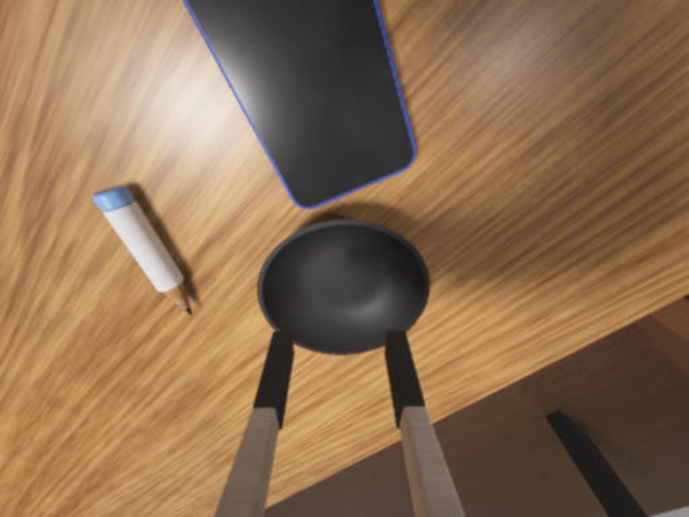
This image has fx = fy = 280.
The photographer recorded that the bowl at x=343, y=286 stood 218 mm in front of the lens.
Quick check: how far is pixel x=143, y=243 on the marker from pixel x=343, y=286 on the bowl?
about 138 mm

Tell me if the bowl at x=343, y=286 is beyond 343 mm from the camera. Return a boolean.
false

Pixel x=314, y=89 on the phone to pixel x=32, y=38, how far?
about 137 mm

